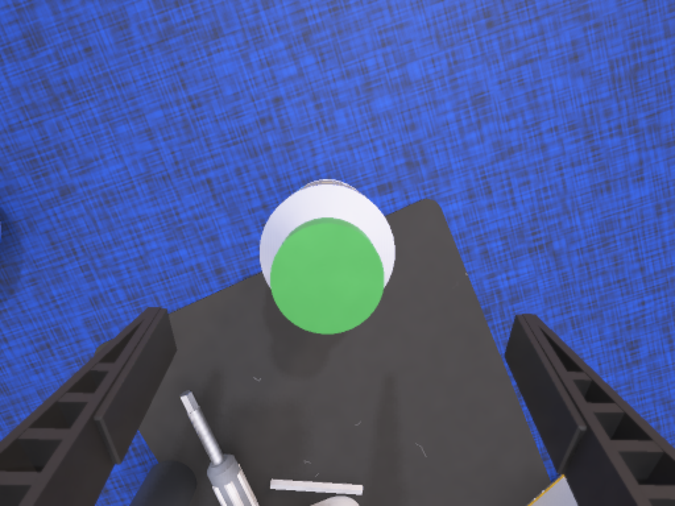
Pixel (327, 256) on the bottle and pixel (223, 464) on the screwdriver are 17.5cm apart.
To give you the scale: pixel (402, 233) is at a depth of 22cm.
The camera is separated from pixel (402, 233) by 22cm.
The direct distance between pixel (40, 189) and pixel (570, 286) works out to 28.4cm.
